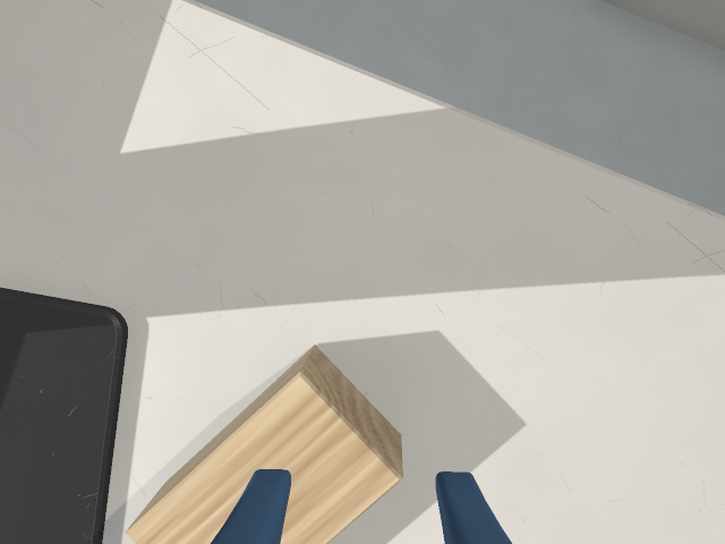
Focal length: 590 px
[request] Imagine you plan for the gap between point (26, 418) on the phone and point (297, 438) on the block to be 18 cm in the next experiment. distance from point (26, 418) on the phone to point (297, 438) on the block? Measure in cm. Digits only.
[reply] 11.9
